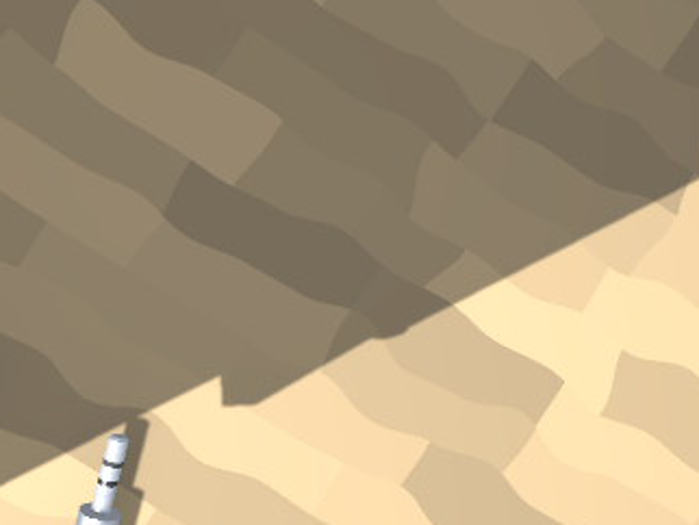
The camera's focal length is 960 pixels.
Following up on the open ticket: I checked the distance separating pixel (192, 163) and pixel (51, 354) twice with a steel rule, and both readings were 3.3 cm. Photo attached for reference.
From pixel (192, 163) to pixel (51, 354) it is 3.3 cm.
